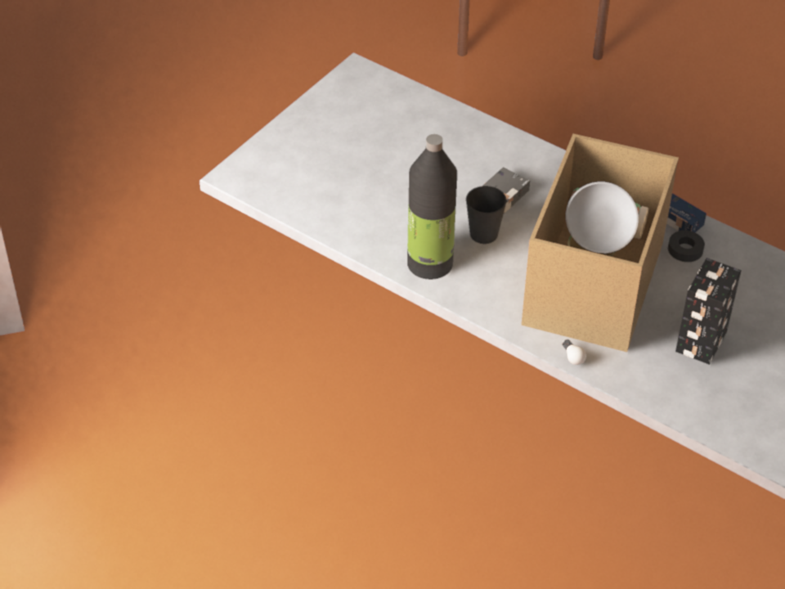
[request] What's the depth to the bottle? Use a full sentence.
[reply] The depth at the bottle is 9.5 feet.
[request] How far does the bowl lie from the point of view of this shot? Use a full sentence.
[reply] The depth at the bowl is 9.6 feet.
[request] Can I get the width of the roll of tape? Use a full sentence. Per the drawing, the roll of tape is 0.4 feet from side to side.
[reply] The true width of the roll of tape is 0.4 feet.
